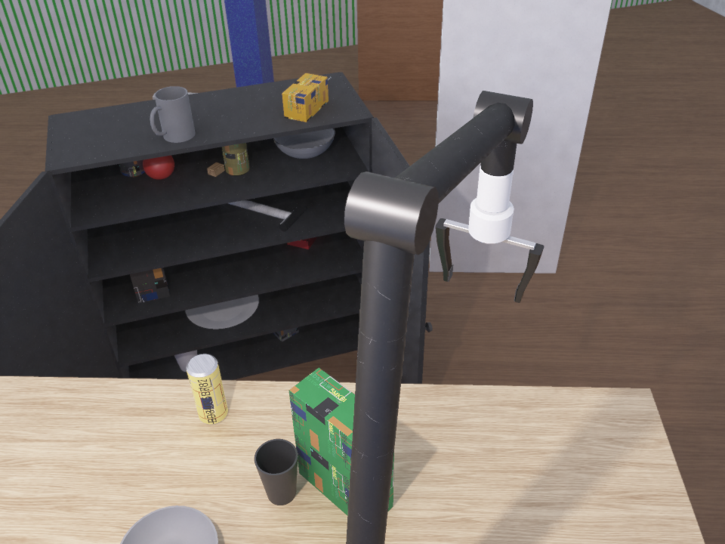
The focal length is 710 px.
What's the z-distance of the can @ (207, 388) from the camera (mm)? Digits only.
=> 1204
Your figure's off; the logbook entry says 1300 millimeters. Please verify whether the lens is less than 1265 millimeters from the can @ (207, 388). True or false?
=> false
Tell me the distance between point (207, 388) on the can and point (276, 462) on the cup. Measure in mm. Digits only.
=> 191
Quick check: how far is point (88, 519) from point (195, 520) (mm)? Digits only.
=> 196
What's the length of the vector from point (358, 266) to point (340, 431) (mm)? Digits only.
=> 1290
